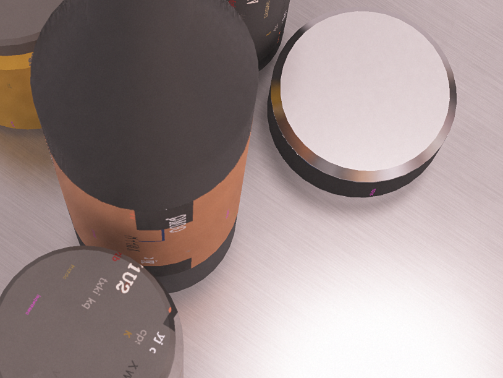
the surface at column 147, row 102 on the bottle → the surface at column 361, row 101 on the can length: 21.8 cm
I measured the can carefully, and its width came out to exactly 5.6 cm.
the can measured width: 5.6 cm
